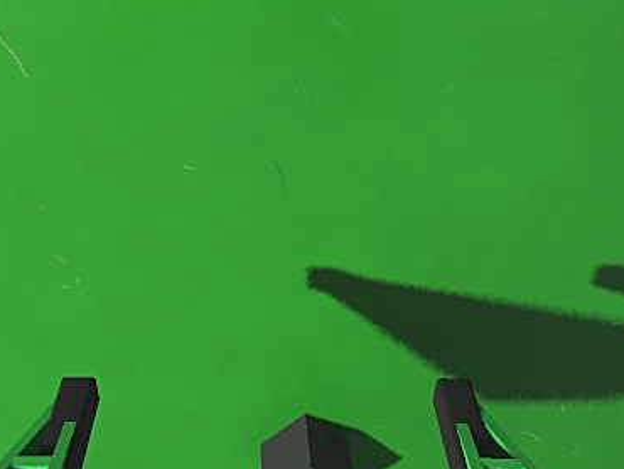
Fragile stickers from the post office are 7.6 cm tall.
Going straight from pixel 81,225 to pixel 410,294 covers 9.4 cm.
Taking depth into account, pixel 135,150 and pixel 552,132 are 10.3 cm apart.
